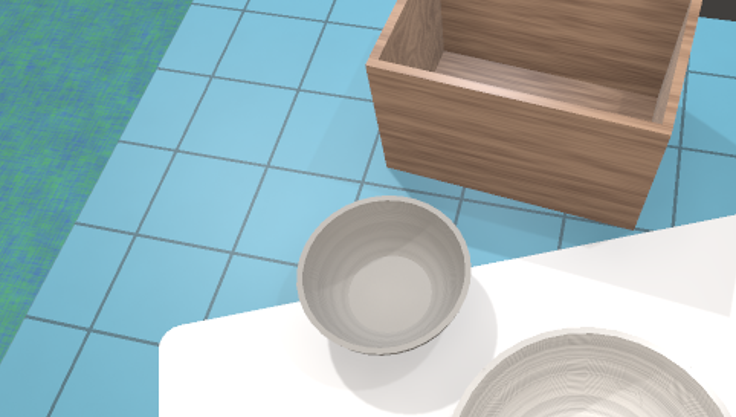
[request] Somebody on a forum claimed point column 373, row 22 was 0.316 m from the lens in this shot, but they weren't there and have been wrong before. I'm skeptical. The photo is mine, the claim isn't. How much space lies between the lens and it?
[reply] 0.481 m.
